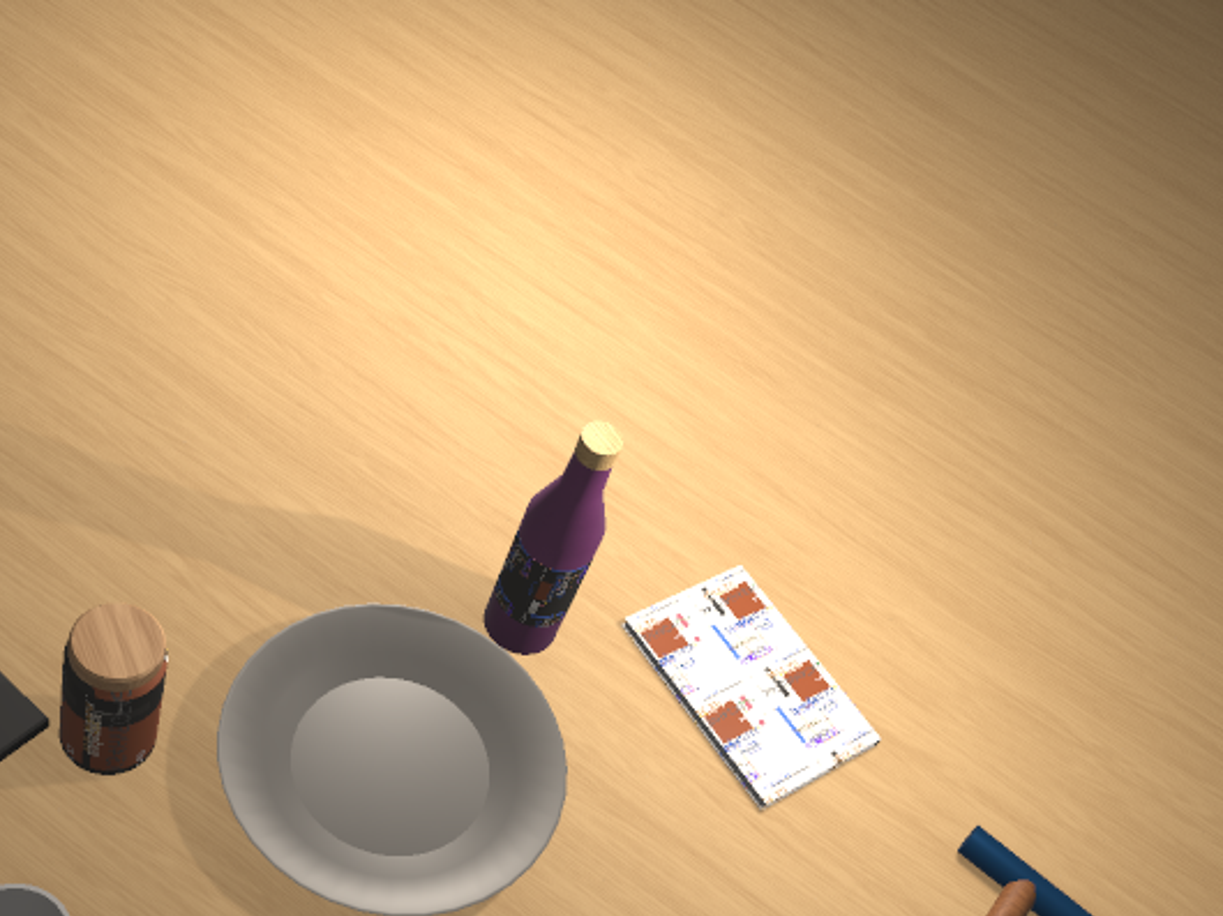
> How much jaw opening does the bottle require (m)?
0.057 m wide.
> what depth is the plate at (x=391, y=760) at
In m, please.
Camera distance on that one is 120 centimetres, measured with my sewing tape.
The answer is 1.2 m.
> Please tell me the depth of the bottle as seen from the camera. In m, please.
1.181 m.
